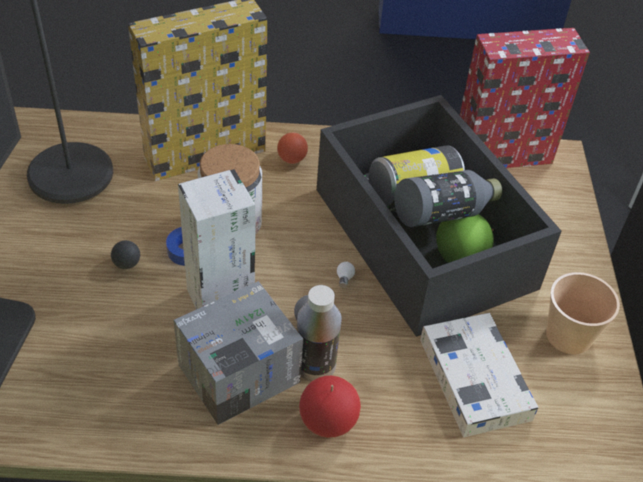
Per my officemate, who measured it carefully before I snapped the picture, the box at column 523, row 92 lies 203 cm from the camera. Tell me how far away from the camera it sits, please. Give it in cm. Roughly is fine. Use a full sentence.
The camera sees the box at column 523, row 92 at a depth of 203 cm.
